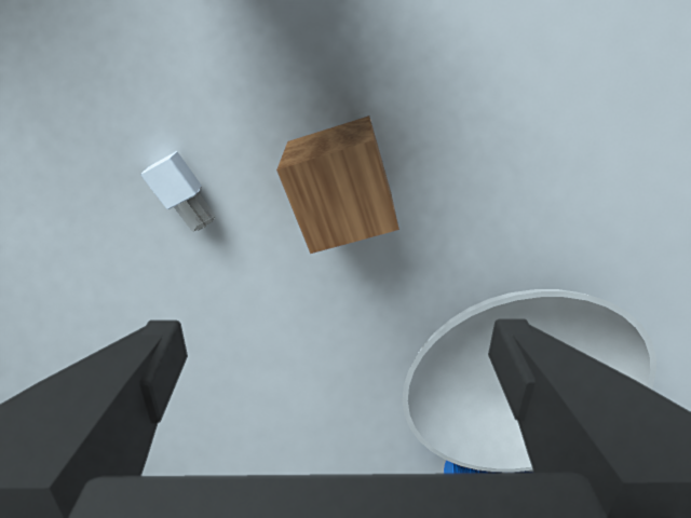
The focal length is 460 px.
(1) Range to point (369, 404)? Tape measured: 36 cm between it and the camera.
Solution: 36 cm
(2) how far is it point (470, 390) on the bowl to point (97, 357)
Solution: around 28.3 cm
